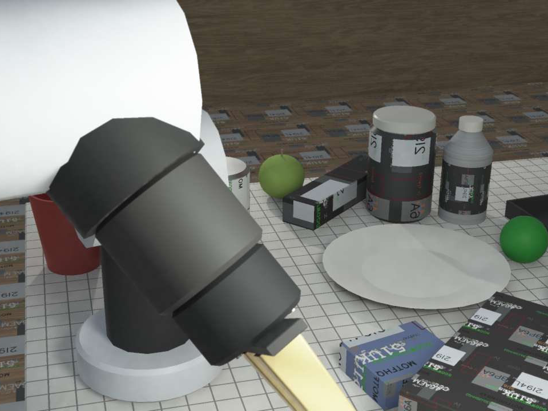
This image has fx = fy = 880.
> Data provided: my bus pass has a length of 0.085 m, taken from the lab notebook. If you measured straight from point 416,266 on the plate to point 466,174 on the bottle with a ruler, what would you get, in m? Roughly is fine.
They're about 0.16 m apart.
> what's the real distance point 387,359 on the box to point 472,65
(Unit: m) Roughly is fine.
They're about 4.24 m apart.
